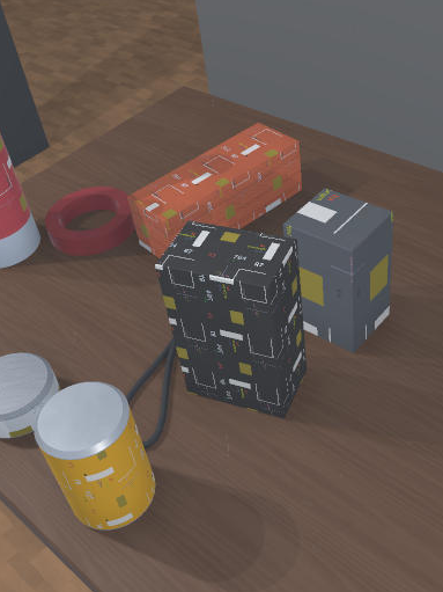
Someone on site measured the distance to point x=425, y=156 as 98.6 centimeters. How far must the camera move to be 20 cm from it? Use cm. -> 78.6 cm
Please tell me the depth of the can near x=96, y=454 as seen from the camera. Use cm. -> 51.9 cm
